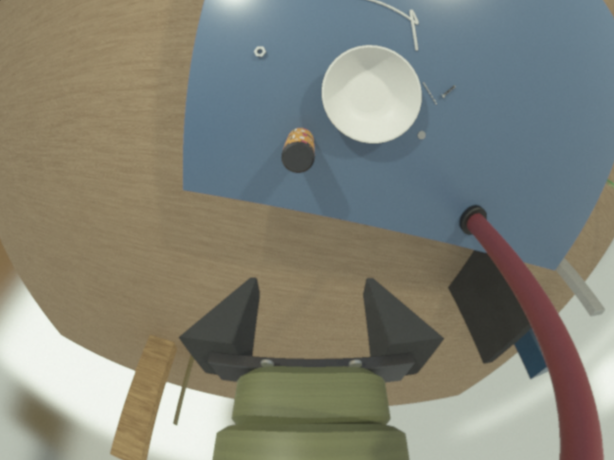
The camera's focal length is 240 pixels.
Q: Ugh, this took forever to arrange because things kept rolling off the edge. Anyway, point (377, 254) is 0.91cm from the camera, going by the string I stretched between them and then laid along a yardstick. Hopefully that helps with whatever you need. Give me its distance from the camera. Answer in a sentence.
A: That 0.91cm doesn't fit this picture. I'd estimate 153.8cm.
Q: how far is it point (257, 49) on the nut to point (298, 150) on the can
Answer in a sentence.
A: I get 23.3cm.
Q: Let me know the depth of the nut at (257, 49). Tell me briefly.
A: About 36.5cm.
